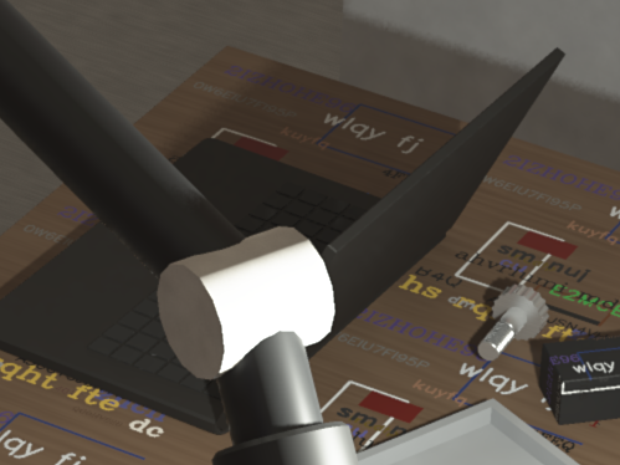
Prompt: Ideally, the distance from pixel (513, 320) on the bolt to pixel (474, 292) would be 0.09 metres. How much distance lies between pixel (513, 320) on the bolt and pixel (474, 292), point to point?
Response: Somewhere around 0.08 metres.

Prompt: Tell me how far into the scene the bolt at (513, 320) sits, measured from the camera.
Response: It's roughly 2.81 metres from the lens.

